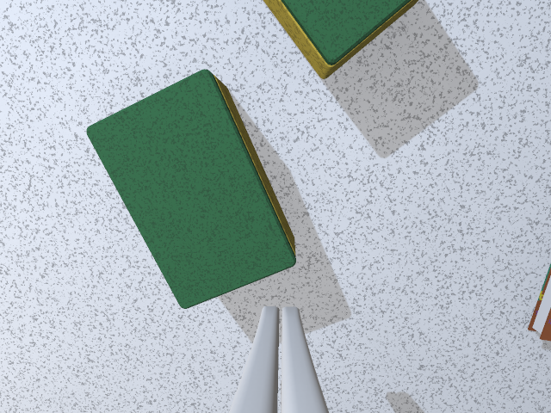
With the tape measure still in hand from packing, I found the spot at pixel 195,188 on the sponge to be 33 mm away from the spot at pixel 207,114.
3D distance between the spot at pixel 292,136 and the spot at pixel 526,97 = 125 mm
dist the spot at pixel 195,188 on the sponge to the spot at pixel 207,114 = 33 mm
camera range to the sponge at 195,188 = 139 mm
